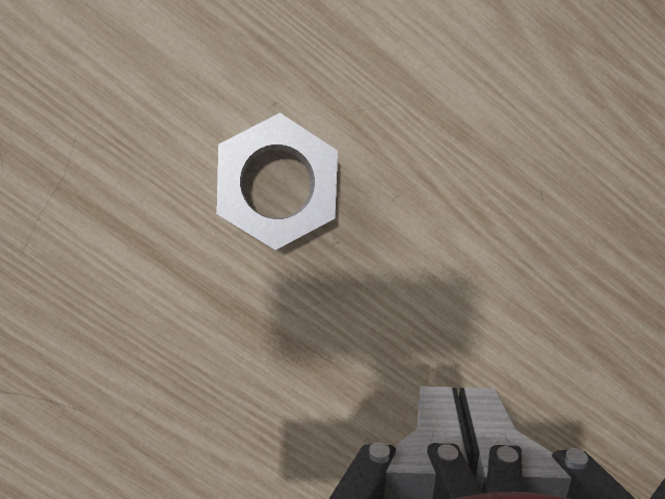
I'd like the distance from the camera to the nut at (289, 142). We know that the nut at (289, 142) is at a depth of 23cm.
23cm
